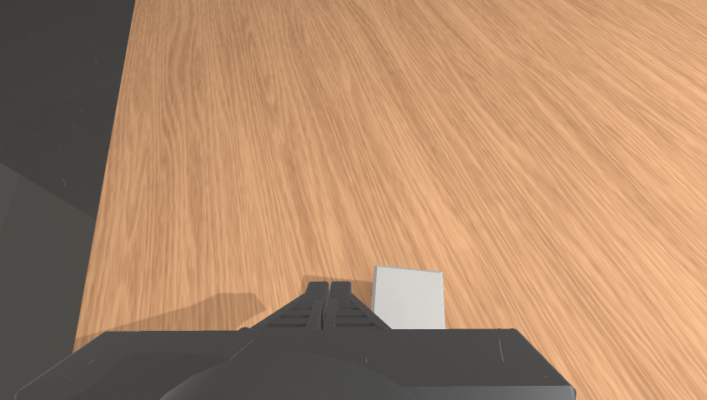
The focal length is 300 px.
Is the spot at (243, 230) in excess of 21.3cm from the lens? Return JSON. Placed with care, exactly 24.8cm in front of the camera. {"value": true}
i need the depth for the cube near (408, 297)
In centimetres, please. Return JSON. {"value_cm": 17.5}
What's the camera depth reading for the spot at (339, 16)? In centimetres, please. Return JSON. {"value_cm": 42.1}
